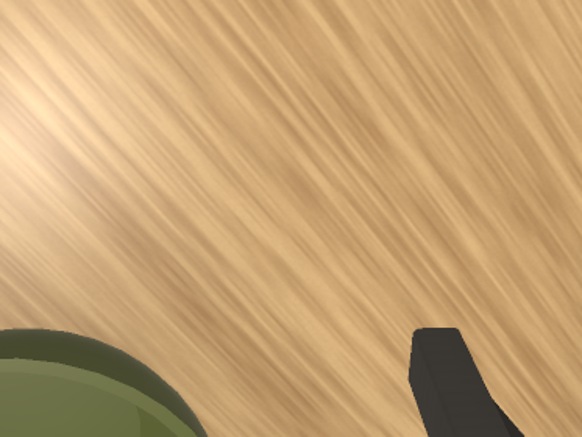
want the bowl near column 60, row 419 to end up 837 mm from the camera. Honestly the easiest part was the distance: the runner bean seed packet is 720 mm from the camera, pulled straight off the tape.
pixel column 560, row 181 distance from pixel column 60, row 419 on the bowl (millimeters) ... 122
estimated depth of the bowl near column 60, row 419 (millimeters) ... 184
